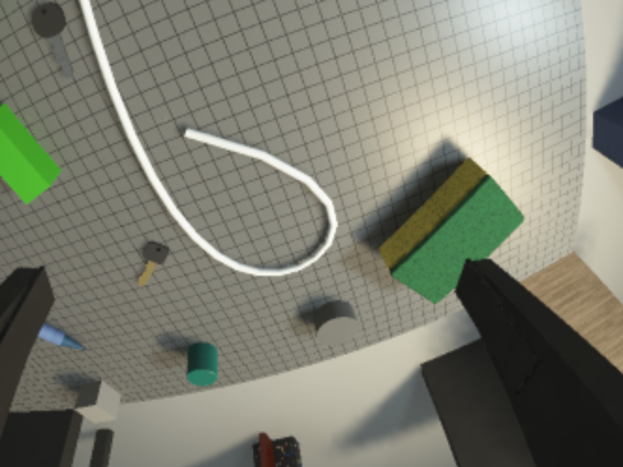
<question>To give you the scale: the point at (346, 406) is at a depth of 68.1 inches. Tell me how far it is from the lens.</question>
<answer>68.1 inches</answer>
